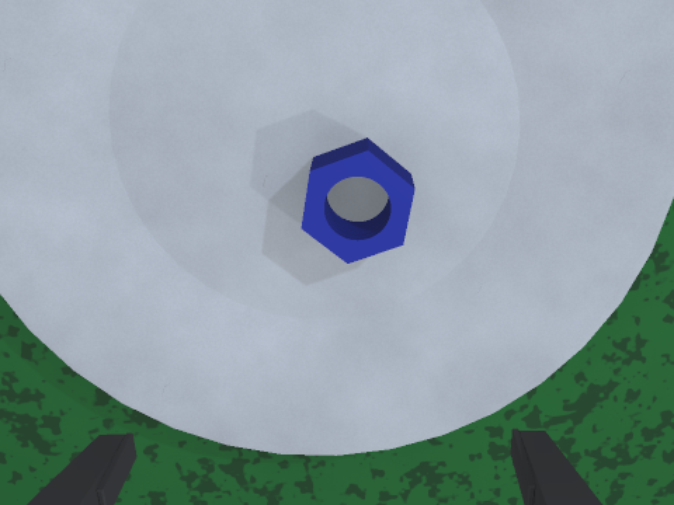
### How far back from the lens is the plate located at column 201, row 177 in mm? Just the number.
275

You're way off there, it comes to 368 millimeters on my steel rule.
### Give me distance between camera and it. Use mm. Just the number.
368

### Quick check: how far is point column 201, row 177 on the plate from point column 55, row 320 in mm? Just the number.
108

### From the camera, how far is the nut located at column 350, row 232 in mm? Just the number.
359

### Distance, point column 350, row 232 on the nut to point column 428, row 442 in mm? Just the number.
157

